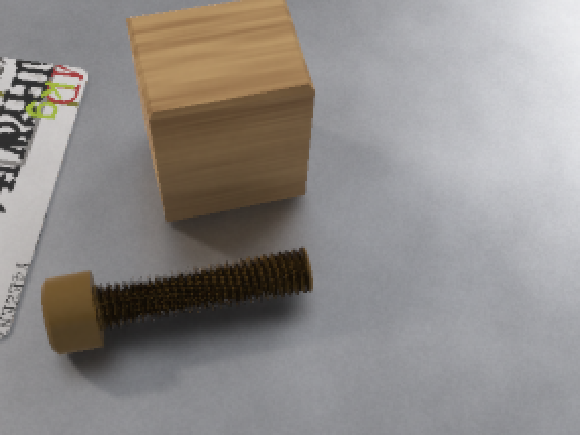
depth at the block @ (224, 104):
8.1in
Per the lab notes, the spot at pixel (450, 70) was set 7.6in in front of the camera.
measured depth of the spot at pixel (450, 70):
7.6in
